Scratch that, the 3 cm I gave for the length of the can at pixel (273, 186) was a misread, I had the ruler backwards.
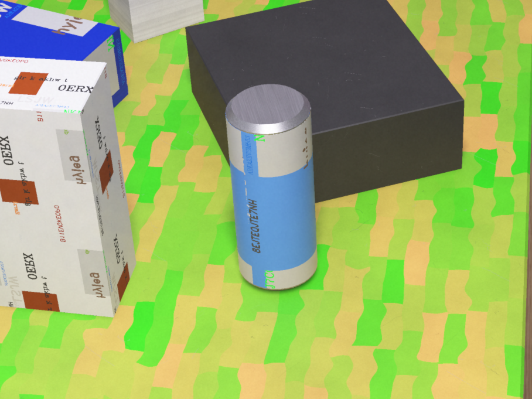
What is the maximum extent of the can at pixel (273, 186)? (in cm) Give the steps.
Depth: about 93.2 cm
Edges: (267, 84), (276, 290)
Size in pixels = sqrt((276 - 267)^2 + (290 - 84)^2) = 206 px
Focal length: about 1450 px
Physical size = depth * size in pixels / focal length = 93.2 * 206 / 1450 = 13.2 cm
